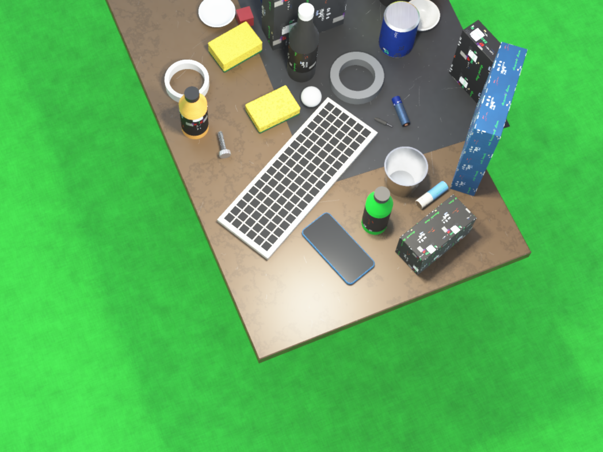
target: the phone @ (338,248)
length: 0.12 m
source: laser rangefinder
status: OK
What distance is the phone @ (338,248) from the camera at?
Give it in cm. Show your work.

Physical size ≈ 12.0 cm (given)
Edges: (313, 221), (362, 275)
Size in pixels = √((362 − 313)² + (275 − 221)²) = 73 px
Focal length ≈ 1140 px
Distance from the camera = focal length × physical size / size in pixels = 1140 × 12.0 / 73 = 187.4 cm
